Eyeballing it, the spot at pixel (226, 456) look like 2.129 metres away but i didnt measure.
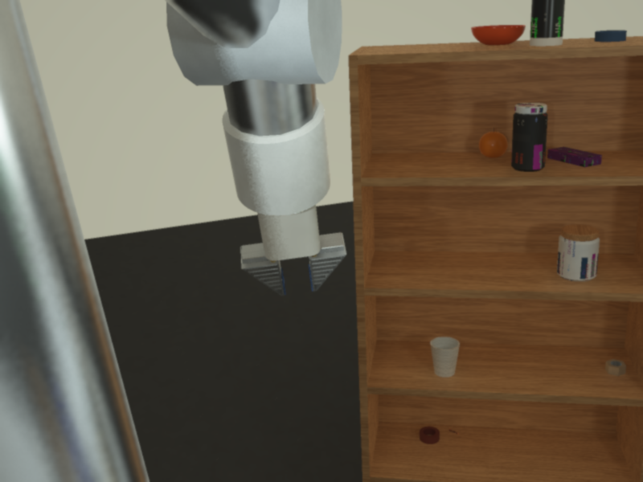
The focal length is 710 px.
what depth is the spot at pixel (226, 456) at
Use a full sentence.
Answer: The depth of the spot at pixel (226, 456) is 2.255 metres.
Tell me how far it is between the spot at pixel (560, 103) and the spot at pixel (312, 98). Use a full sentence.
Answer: Going straight from the spot at pixel (560, 103) to the spot at pixel (312, 98) covers 1.235 metres.
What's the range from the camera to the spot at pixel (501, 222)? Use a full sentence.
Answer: The spot at pixel (501, 222) is at a depth of 1.7 metres.
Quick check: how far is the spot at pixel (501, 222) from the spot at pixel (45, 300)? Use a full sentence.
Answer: The straight-line distance between the spot at pixel (501, 222) and the spot at pixel (45, 300) is 1.543 metres.
